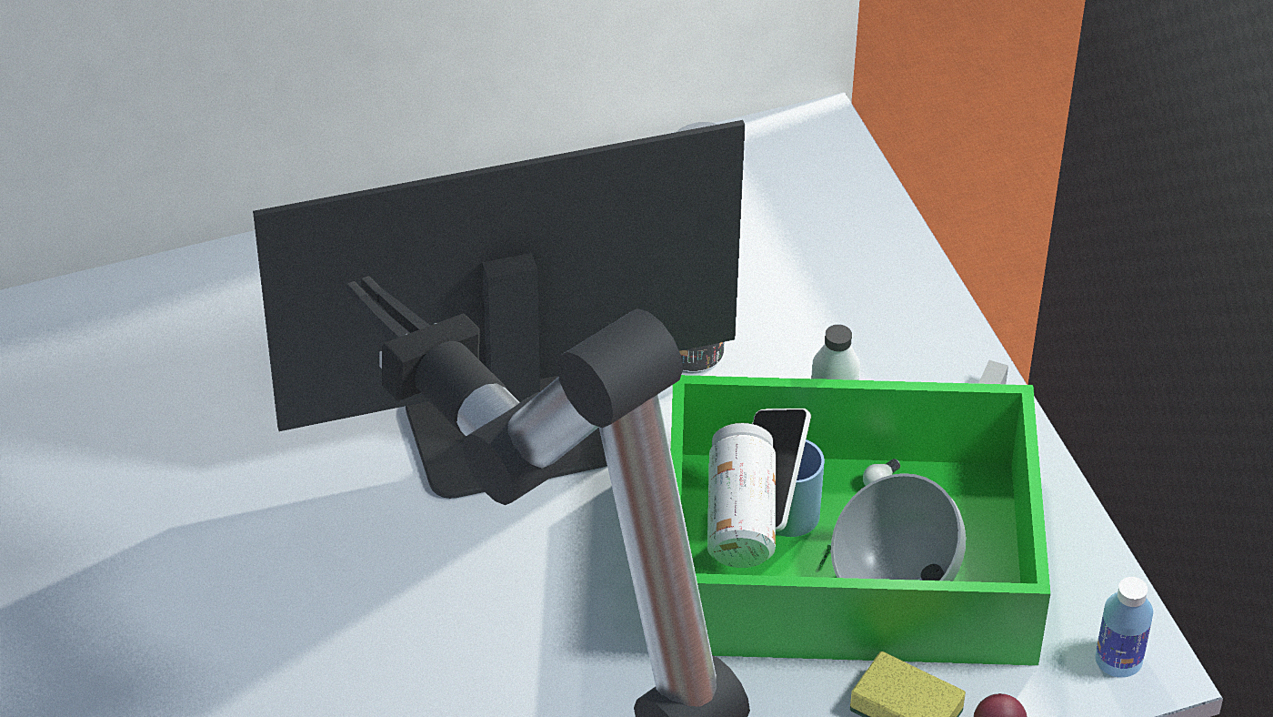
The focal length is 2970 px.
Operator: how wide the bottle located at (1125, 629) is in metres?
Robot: 0.05
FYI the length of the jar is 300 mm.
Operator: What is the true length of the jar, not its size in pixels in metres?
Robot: 0.3
